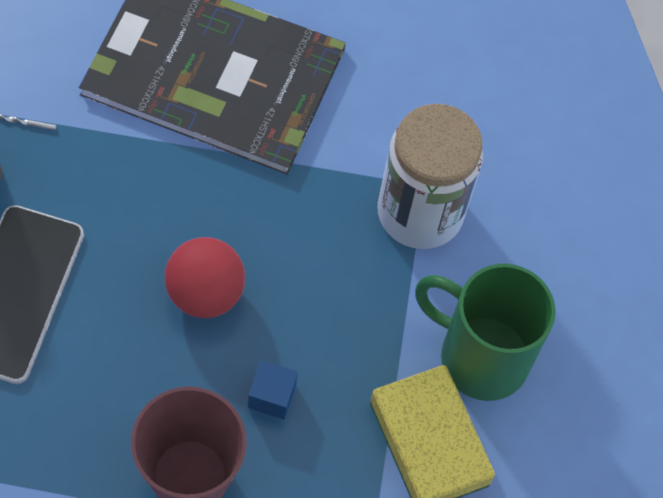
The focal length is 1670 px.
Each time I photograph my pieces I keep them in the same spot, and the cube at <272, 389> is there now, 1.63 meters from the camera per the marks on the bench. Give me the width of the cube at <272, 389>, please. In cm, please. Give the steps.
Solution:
Depth = 163.0 cm (from the question)
Opposite edges: (253, 383), (291, 395)
Size in pixels = sqrt((291 - 253)^2 + (395 - 383)^2) = 40 px
True size = depth * size in pixels / focal length = 163.0 * 40 / 1670 = 3.9 cm
